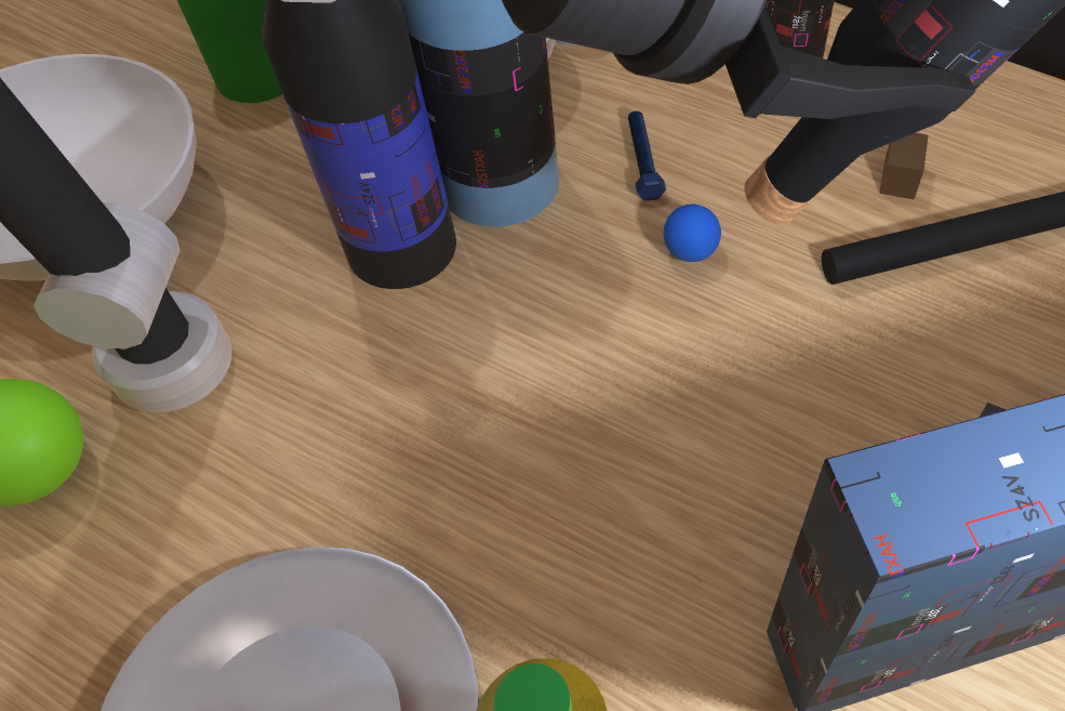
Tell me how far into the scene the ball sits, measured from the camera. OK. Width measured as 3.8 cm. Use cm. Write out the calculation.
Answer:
Physical span = 3.8 cm (from the question)
Opposite edges: (664, 232), (720, 232)
Span in the image = 720 - 664 = 56 px
Focal length ≈ 980 px
Distance = focal length · physical span / span in the image = 980 · 3.8 / 56 = 66.5 cm
